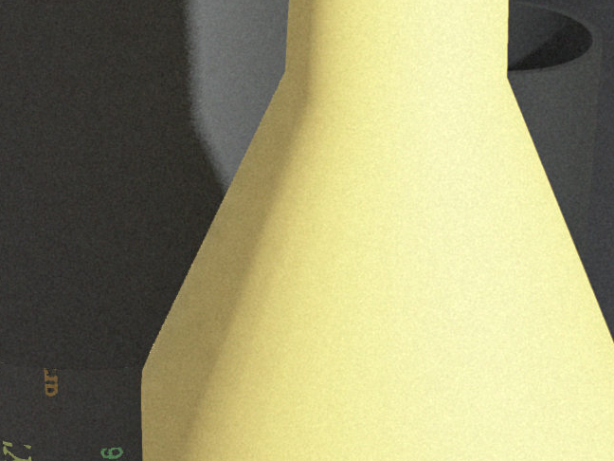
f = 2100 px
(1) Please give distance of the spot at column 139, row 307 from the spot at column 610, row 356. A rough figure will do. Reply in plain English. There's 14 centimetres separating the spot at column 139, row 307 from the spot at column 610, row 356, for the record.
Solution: I get 14 centimetres.
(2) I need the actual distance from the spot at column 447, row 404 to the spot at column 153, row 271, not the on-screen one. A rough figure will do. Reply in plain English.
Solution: I get 14 centimetres.
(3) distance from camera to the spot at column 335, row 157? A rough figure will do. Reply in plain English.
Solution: Depth: 40 centimetres.
